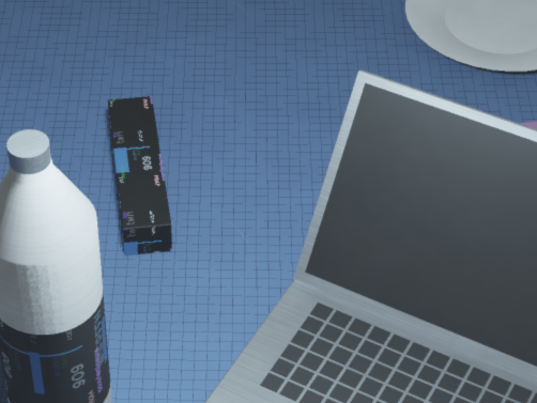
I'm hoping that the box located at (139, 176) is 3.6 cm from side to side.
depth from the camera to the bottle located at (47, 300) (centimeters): 103.3
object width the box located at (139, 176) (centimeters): 4.7
